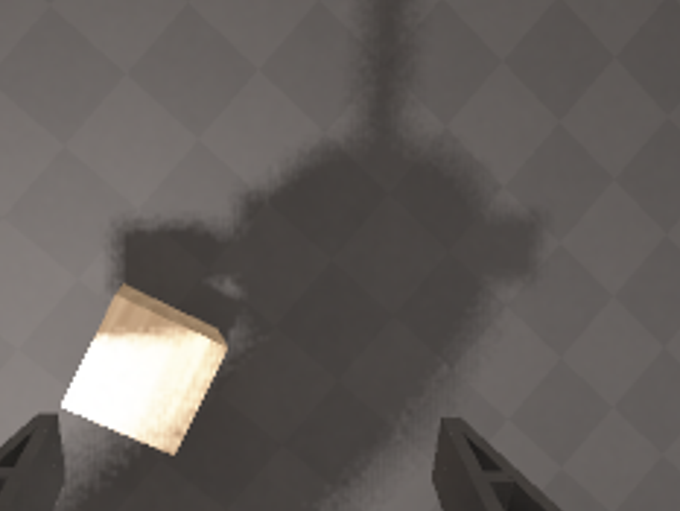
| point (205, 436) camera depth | 28.6 centimetres |
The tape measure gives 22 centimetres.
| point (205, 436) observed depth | 22 centimetres |
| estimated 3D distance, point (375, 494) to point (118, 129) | 15.9 centimetres |
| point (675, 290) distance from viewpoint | 26.7 centimetres |
